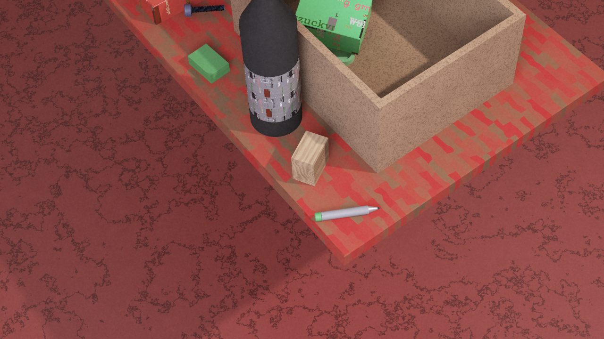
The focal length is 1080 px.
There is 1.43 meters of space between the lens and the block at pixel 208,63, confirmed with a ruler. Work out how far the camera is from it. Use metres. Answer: 1.43 meters.
